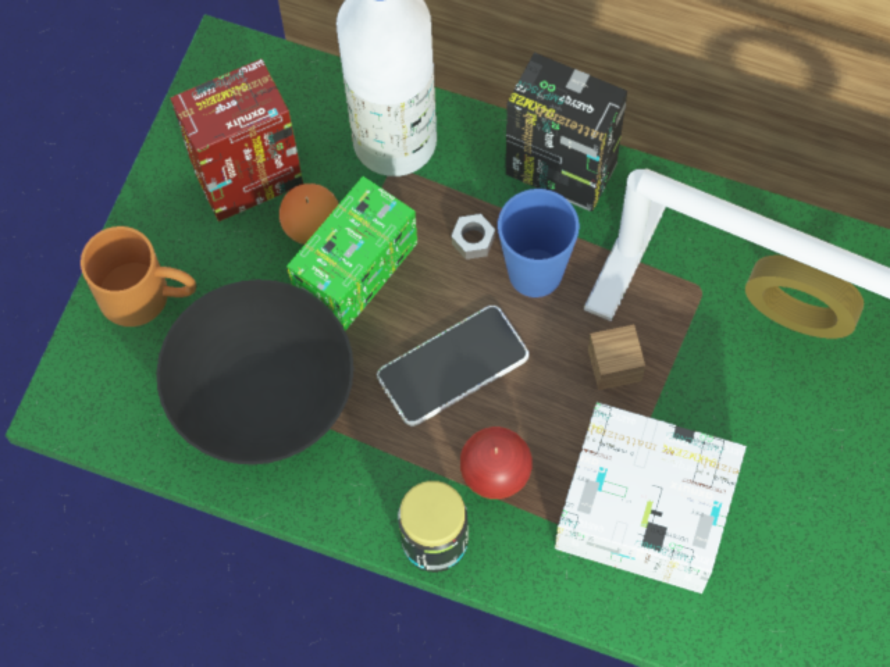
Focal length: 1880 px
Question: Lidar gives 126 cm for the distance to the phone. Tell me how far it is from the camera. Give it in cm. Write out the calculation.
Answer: Distance from the camera ≈ 126.0 cm (given)
So the depth is 126.0 cm.
